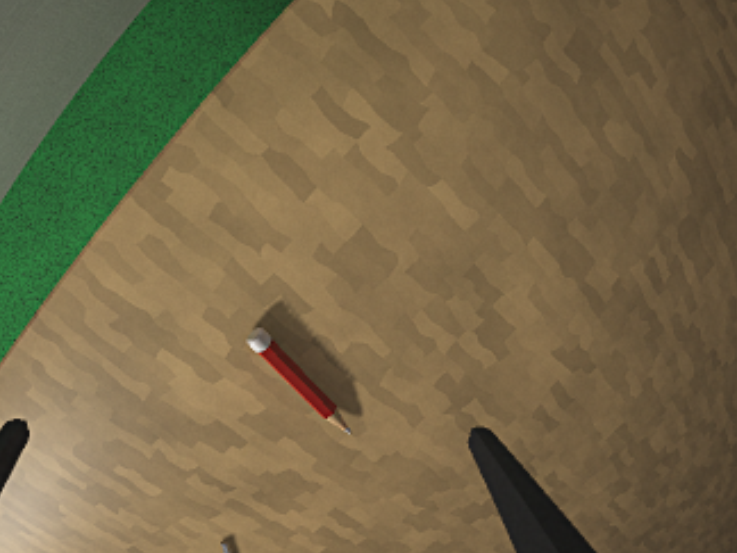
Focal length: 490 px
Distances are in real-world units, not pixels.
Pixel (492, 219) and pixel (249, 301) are 13.3 centimetres apart.
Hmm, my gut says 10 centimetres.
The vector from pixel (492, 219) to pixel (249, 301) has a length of 13.3 centimetres.
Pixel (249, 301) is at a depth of 23.8 centimetres.
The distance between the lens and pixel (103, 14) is 65.3 centimetres.
